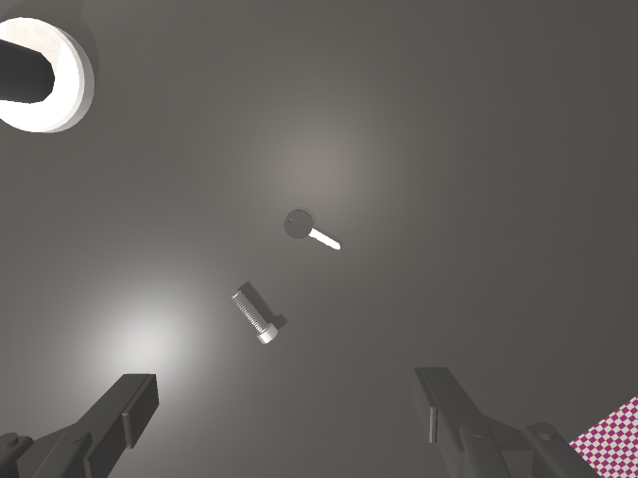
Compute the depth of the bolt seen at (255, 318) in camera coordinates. 16.5 inches
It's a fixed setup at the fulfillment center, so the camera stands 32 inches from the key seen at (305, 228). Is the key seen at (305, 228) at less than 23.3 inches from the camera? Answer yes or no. No
